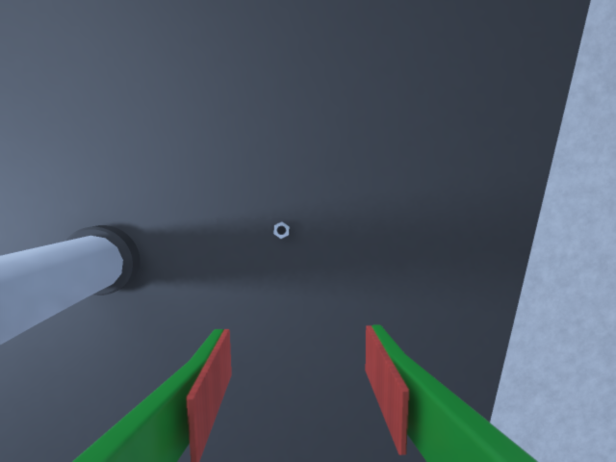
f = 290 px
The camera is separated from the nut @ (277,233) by 37 cm.
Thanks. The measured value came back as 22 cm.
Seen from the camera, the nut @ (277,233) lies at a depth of 22 cm.
